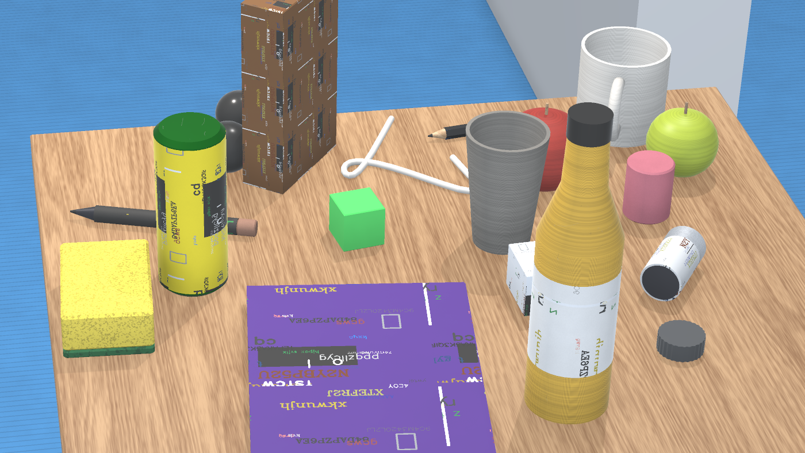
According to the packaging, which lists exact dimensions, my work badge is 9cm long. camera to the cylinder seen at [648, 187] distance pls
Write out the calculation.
True size ≈ 5.9 cm
Edges: (645, 223), (652, 151)
Apparent size = √((652 − 645)² + (223 − 151)²) = 72 px
Focal length ≈ 2150 px
Distance from the camera = focal length × true size ÷ apparent size = 2150 × 5.9 ÷ 72 = 176.2 cm
